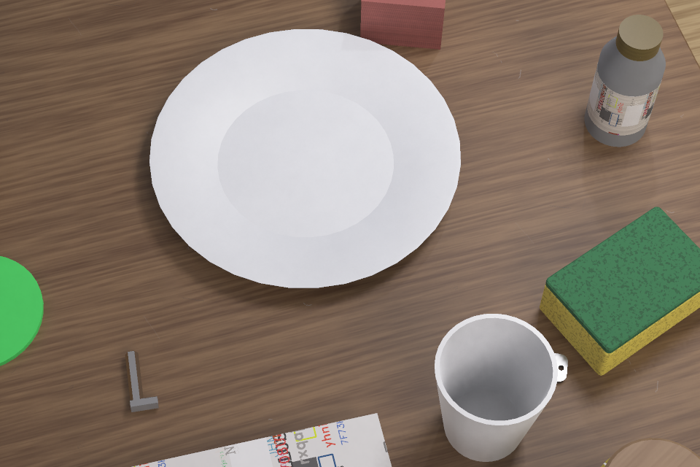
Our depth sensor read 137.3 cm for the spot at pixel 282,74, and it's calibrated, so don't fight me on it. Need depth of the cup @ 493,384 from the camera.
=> 121 cm
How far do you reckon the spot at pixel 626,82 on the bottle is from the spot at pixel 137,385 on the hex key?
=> 48.6 cm
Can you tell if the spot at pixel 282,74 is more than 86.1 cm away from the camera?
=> yes
